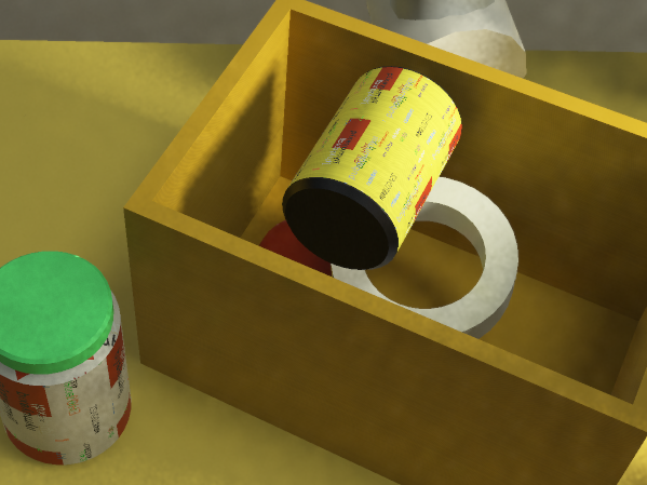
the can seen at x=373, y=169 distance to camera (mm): 676
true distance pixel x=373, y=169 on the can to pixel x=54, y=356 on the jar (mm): 207
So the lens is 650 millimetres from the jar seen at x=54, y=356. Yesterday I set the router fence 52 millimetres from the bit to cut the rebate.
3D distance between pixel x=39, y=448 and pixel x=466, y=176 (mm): 333
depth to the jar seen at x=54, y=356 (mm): 650
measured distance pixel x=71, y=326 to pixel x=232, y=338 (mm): 103
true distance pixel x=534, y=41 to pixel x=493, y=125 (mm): 510
